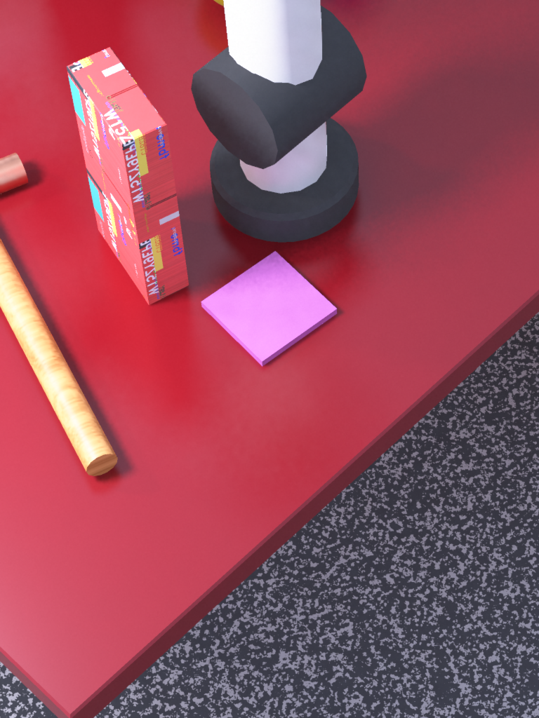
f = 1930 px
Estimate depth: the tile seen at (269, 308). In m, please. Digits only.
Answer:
1.5
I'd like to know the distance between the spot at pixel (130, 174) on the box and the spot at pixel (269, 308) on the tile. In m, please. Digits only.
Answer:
0.2
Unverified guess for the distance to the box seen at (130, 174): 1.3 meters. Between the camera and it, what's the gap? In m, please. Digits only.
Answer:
1.4
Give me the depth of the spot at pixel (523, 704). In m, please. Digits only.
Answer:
2
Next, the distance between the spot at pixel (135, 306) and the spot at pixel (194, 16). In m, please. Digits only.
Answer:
0.3
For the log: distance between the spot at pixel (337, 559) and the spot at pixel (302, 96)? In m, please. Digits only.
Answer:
0.8
